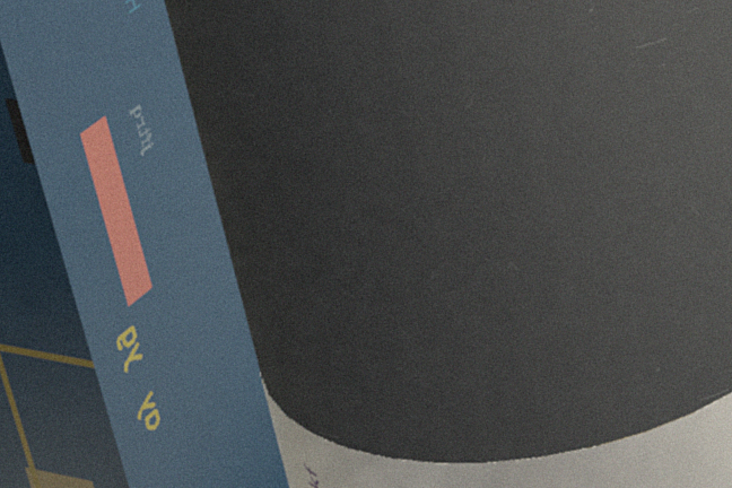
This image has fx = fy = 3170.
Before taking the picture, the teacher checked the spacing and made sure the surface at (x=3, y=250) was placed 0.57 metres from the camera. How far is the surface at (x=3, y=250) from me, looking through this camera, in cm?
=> According to the information above, 57 cm.
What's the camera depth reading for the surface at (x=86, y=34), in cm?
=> 56 cm.
